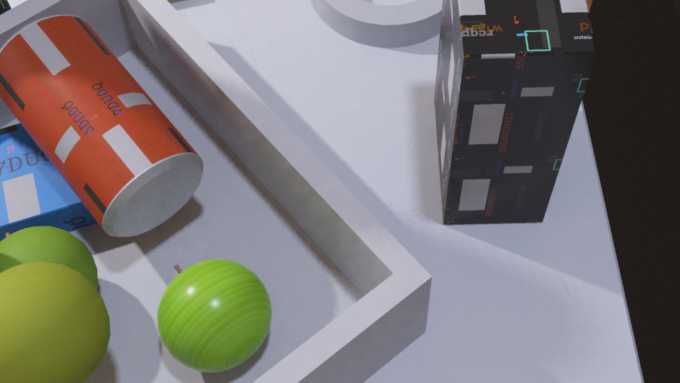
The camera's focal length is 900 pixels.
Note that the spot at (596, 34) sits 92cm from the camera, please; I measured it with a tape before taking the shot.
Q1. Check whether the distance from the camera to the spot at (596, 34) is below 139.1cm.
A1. yes

